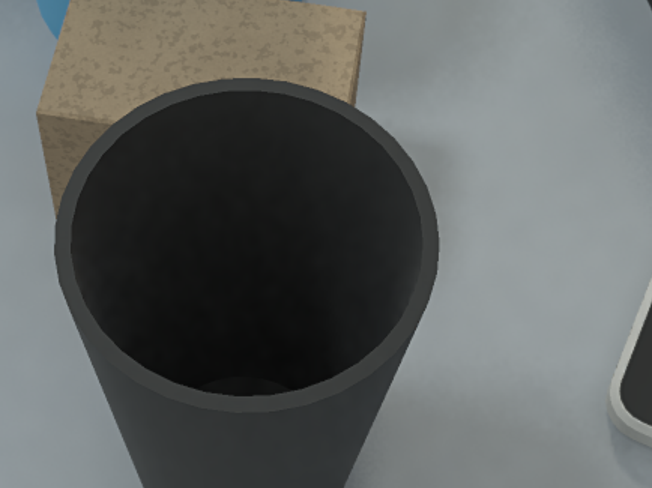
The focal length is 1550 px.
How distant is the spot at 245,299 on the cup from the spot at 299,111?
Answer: approx. 0.07 m
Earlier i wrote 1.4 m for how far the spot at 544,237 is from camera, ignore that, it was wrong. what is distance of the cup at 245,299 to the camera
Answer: approx. 0.358 m
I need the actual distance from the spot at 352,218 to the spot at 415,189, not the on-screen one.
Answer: approx. 0.031 m
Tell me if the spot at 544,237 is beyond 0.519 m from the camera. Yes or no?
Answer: no
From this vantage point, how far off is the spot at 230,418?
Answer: approx. 0.268 m
